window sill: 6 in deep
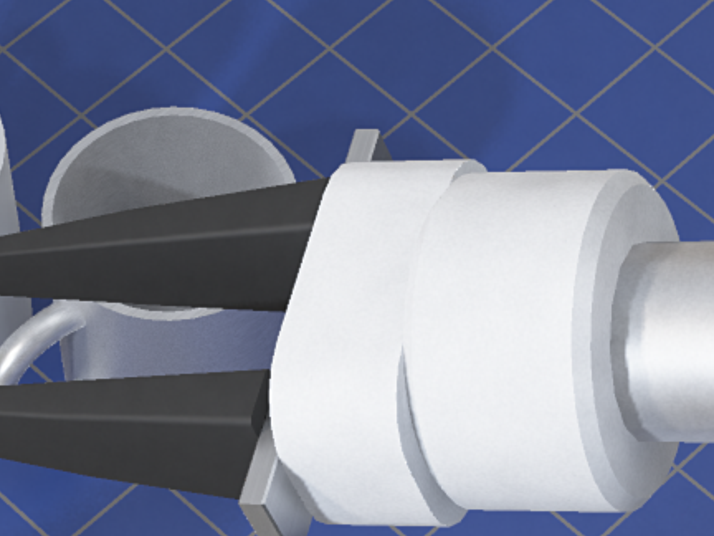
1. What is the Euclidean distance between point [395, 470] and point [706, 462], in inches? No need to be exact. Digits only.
15
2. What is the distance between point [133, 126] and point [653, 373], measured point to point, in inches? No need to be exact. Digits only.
15
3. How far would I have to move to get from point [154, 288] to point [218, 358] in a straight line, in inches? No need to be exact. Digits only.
10
